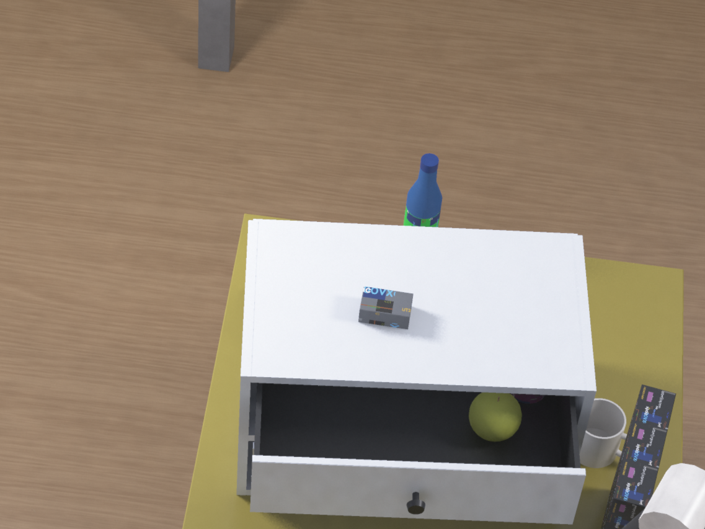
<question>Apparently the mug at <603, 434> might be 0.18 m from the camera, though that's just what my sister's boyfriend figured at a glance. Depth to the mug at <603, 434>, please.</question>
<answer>Approximately 3.28 m</answer>
